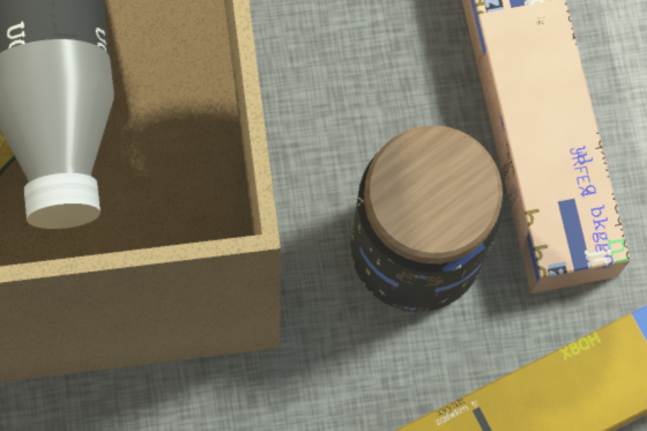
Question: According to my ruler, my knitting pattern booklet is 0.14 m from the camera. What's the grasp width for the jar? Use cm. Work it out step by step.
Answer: Distance ≈ 90.8 cm
Opposite edges: (355, 207), (497, 230)
Size in pixels = √((497 − 355)² + (230 − 207)²) = 144 px
Focal length ≈ 2020 px
Real size = distance × size in pixels / focal length = 90.8 × 144 / 2020 = 6.5 cm
